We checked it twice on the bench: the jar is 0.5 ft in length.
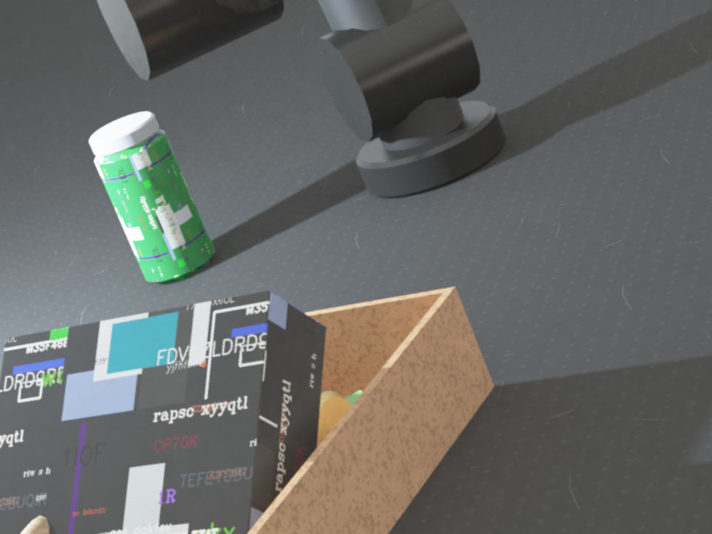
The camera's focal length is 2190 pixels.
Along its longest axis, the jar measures 0.5 ft.
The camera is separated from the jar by 6.3 ft.
